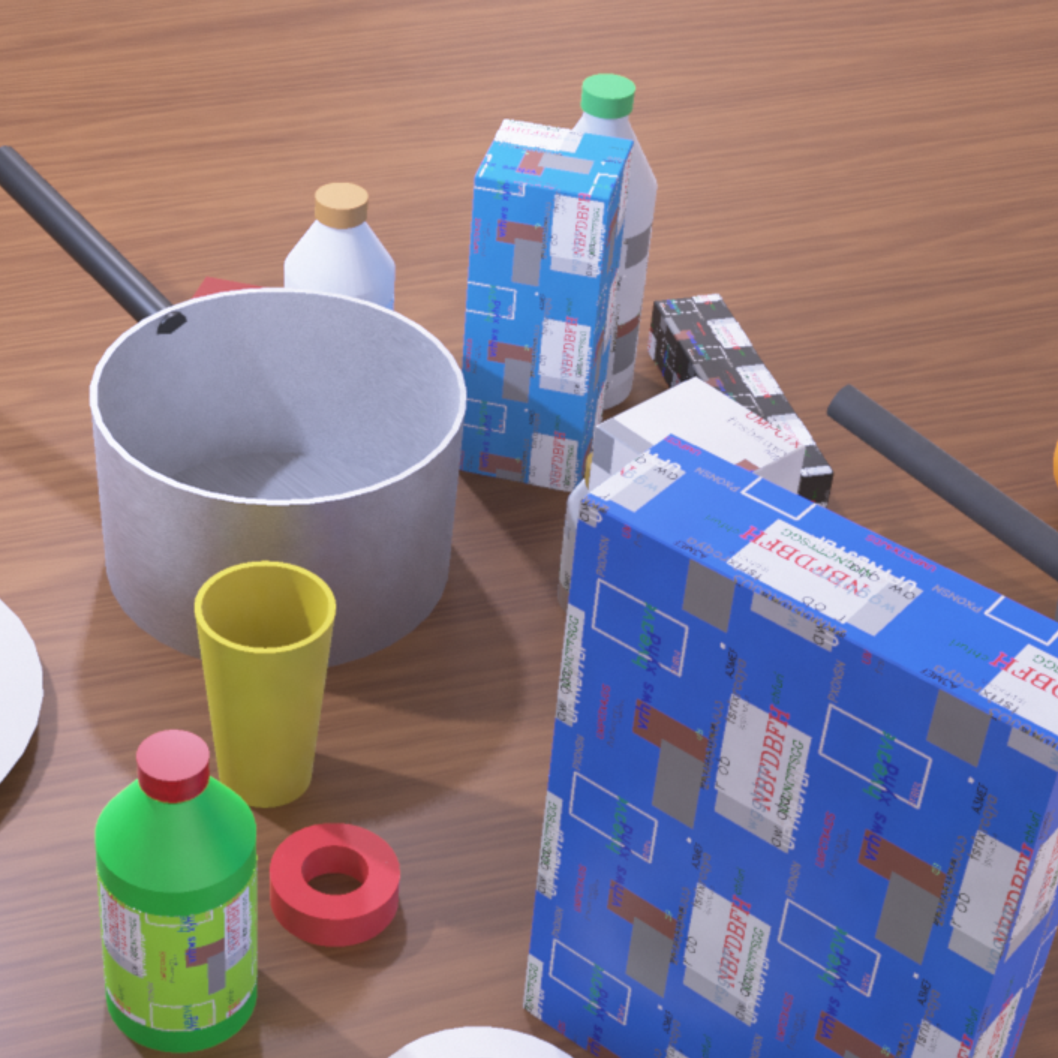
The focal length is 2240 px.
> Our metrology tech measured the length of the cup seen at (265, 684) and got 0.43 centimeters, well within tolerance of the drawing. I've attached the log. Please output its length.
I think there's been a mix-up: it looks like 12.3 centimeters, not 0.43 centimeters.
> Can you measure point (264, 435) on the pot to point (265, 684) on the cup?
30.8 centimeters
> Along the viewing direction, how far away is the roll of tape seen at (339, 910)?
Maybe 103.6 centimeters.
